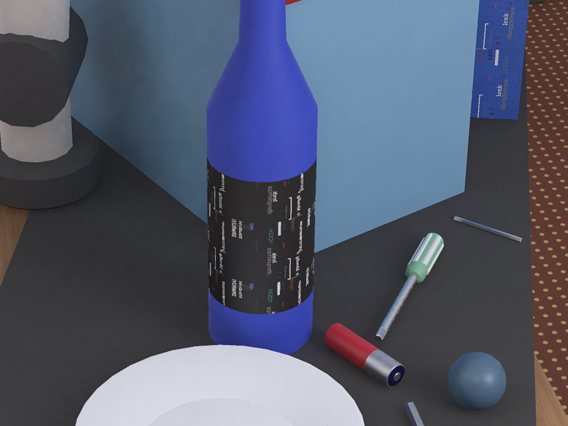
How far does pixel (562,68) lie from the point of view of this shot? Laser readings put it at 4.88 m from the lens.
It's 4.88 m.

